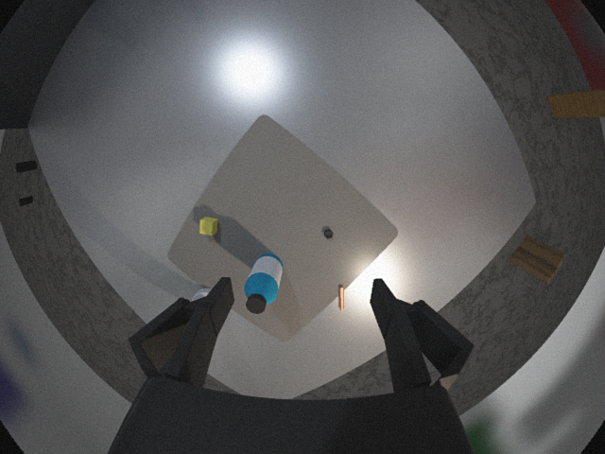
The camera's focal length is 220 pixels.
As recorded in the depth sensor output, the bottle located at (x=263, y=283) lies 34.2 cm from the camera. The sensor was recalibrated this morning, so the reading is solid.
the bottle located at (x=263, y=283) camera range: 34.2 cm.
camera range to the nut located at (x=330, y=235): 42.8 cm.
